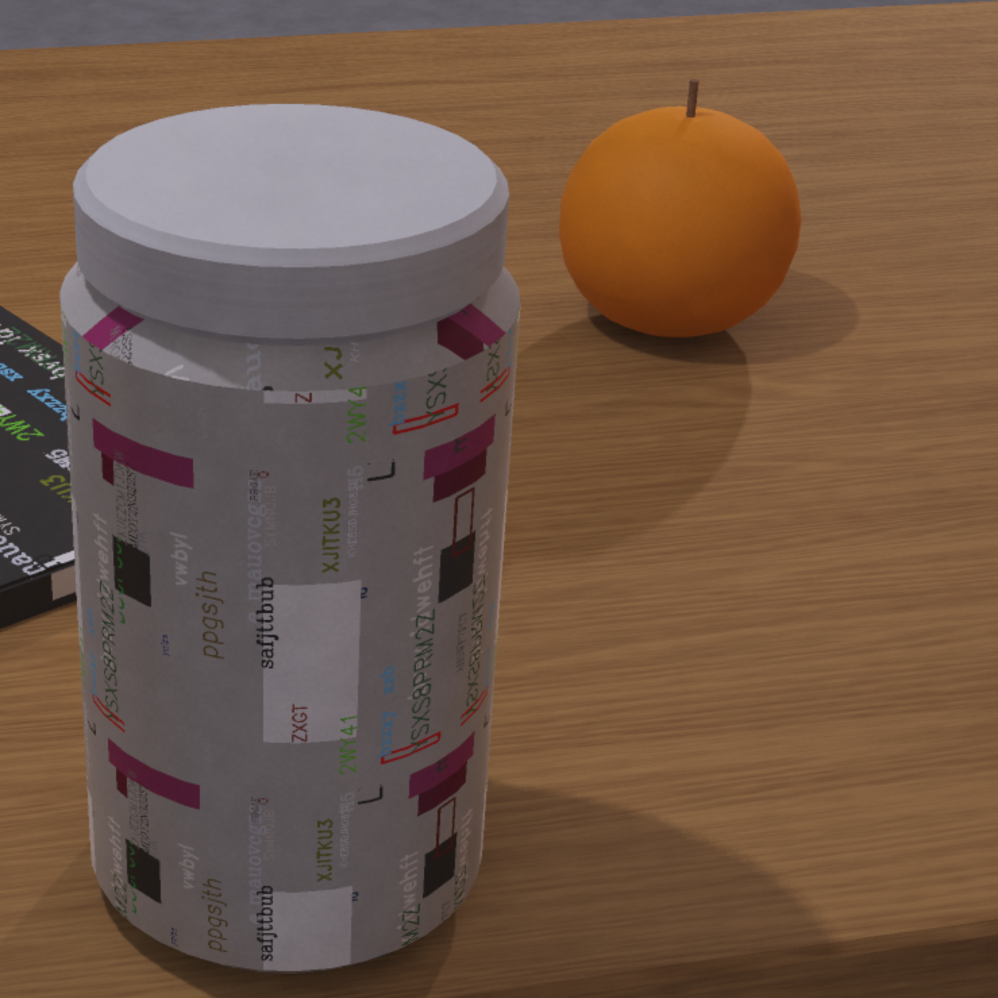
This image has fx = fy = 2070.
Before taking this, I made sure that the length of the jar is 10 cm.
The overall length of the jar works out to 10 cm.
